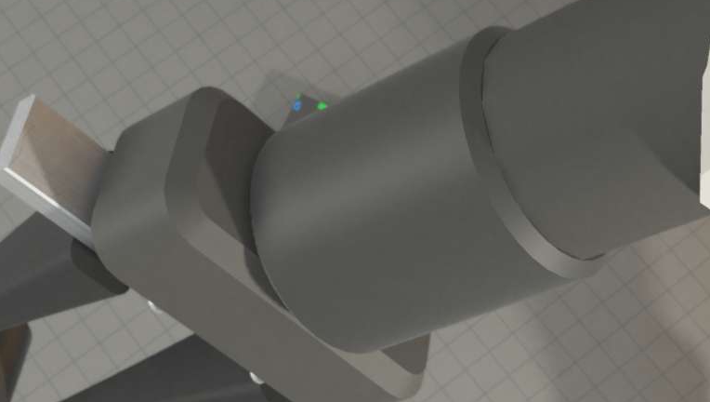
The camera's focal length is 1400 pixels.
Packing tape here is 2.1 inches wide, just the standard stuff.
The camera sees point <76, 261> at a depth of 12.4 inches.
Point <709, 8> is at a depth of 9.5 inches.
